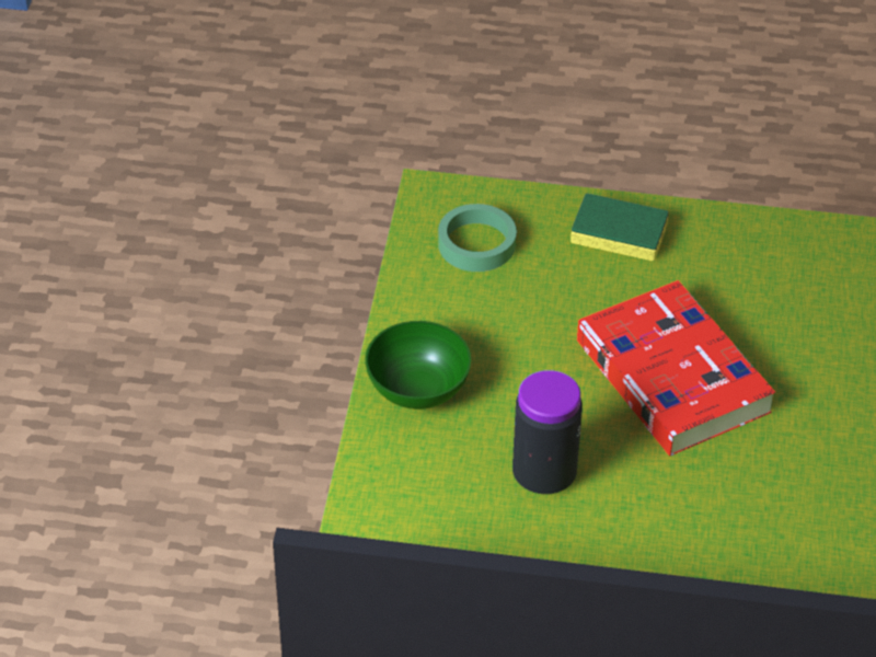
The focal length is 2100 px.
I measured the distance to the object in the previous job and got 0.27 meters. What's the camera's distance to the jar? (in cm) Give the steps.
True size ~ 7.1 cm
Endpoints: (514, 429), (580, 435)
Apparent size = sqrt((580 - 514)**2 + (435 - 429)**2) = 66 px
Depth = focal length * true size / apparent size = 2100 * 7.1 / 66 = 225.9 cm
